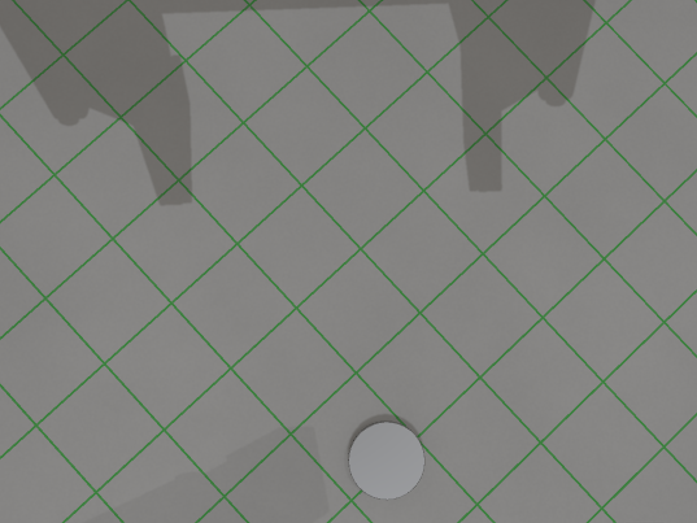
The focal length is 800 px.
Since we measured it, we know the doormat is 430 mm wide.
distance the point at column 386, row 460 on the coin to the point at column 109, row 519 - 67 mm
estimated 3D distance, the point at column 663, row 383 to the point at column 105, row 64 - 158 mm
